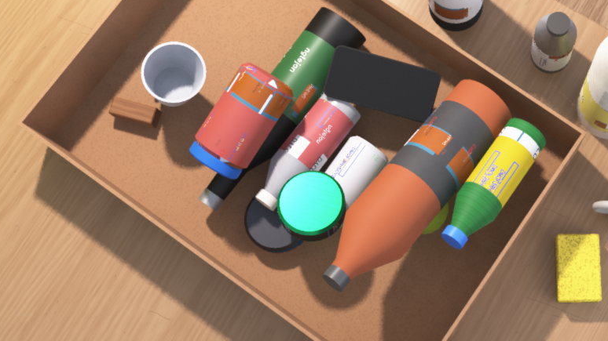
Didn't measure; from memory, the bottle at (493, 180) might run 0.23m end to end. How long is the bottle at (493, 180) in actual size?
0.18m

